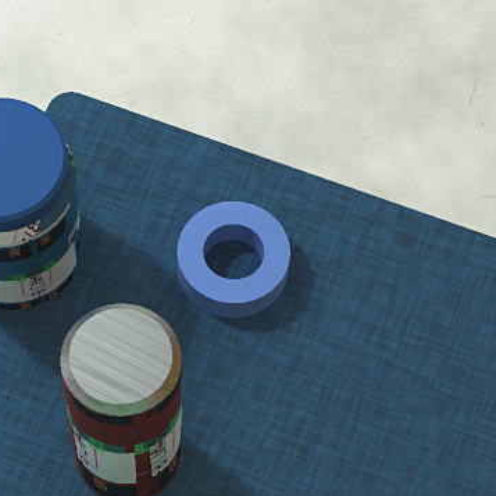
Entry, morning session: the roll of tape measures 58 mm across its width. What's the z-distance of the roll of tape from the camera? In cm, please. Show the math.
True size ≈ 5.8 cm (given)
Edge pixels: (177, 259), (289, 259)
Size in the image = 289 - 177 = 112 px
Focal length ≈ 1700 px
Distance = focal length × true size / size in the image = 1700 × 5.8 / 112 = 88.0 cm
